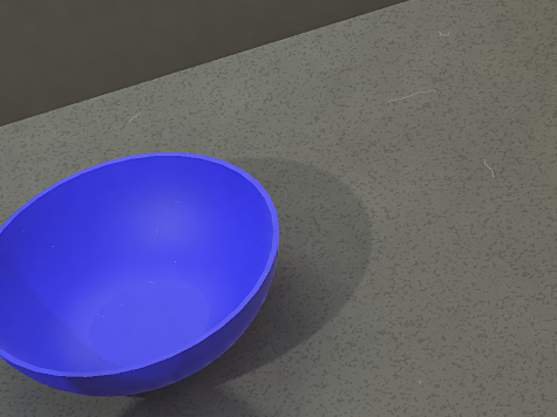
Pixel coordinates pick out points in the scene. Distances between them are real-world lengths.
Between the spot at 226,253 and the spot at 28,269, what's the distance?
about 108 millimeters
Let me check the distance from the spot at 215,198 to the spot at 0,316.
about 132 millimeters
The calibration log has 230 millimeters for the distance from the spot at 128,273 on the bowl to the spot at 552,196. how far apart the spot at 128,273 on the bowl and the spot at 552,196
230 millimeters
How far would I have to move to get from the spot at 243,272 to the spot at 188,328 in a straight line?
about 41 millimeters
